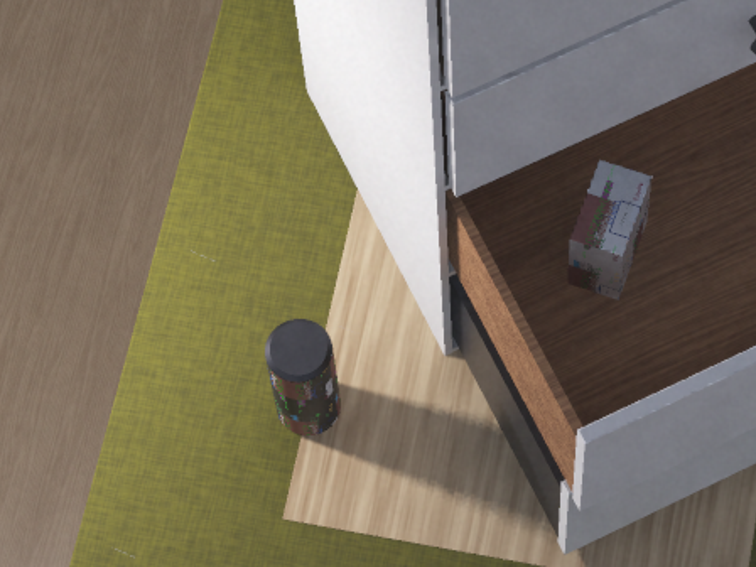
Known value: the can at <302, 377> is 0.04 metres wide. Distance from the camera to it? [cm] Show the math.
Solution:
Physical size ≈ 4.0 cm (as stated)
Edge pixels: (271, 382), (334, 371)
Size in the image = √((334 - 271)² + (382 - 371)²) = 64 px
Focal length ≈ 2890 px
Distance = focal length · physical size / size in the image = 2890 · 4.0 / 64 = 180.6 cm
